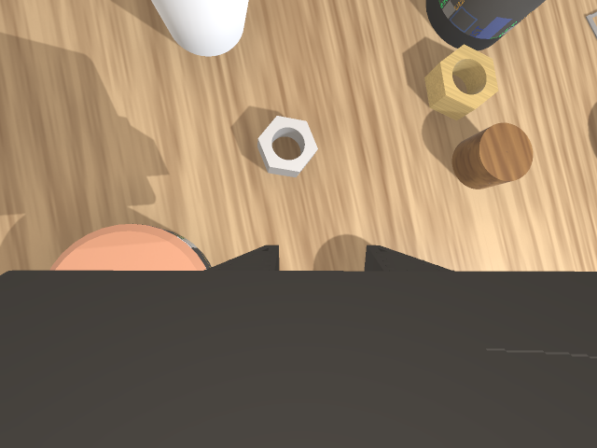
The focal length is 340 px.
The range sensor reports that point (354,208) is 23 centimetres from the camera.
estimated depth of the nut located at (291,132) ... 21.7 centimetres.
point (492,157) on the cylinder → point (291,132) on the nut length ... 12.8 centimetres.
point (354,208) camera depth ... 23 centimetres.
